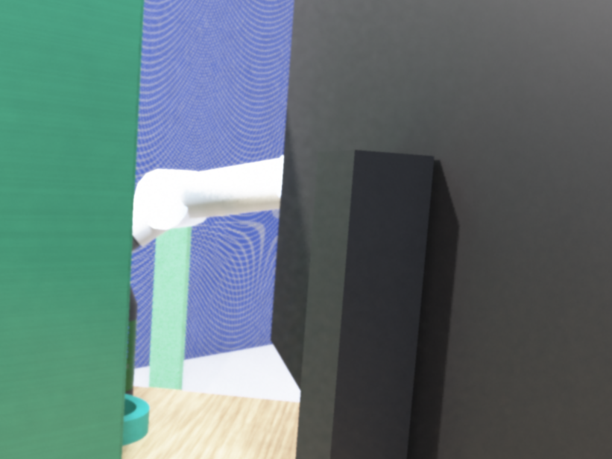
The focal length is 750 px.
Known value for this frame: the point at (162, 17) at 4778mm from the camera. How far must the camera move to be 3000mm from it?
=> 1778mm
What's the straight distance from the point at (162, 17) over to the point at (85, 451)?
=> ~4395mm
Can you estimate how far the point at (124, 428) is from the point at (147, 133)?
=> ~4063mm
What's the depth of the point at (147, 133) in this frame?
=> ~4777mm
